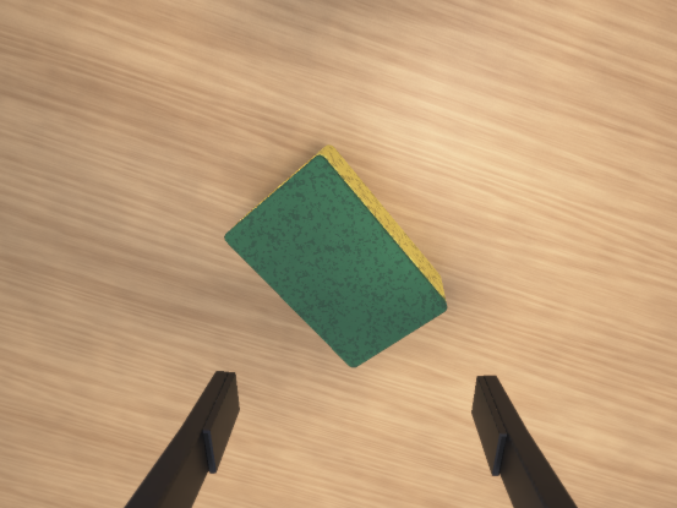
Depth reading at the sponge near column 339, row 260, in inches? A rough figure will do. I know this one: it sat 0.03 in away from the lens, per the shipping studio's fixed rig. I think there's been a mix-up: it looks like 8 in, not 0.03 in.
